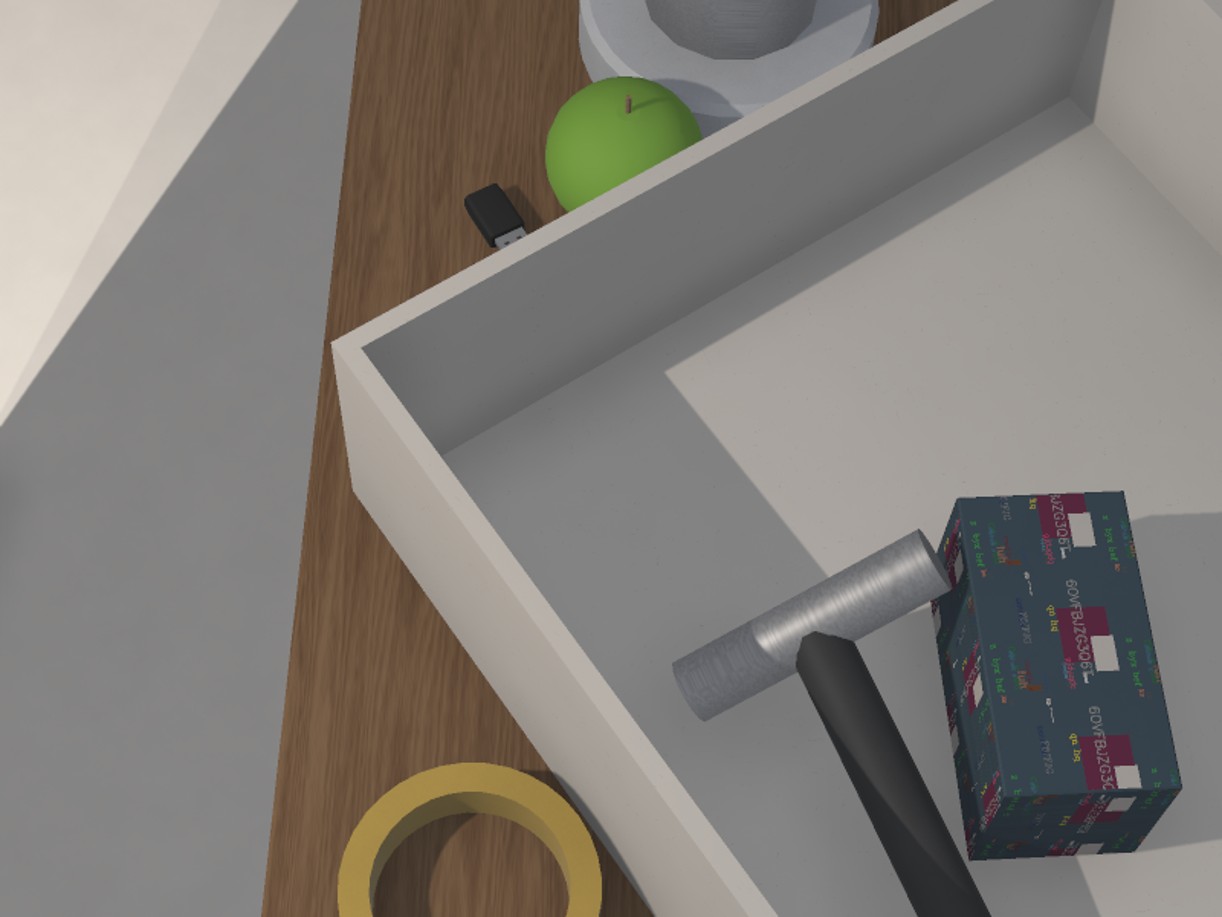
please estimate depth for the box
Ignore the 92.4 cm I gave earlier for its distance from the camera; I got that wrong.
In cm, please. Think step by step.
Physical size: about 14.1 cm
Opposite edges: (1027, 496), (1079, 854)
Size in pixels = sqrt((1079 - 1027)^2 + (854 - 496)^2) = 362 px
Focal length: about 2200 px
Distance from the camera = focal length * physical size / size in pixels = 2200 * 14.1 / 362 = 85.7 cm
